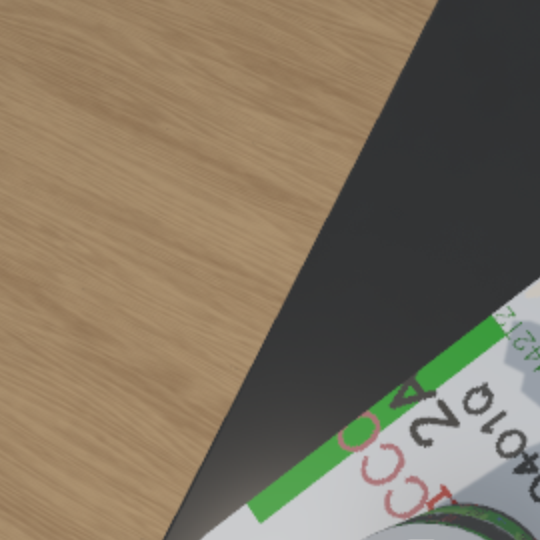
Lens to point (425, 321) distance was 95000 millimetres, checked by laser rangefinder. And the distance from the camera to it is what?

That 95000 millimetres doesn't fit this picture. I'd estimate 367 millimetres.

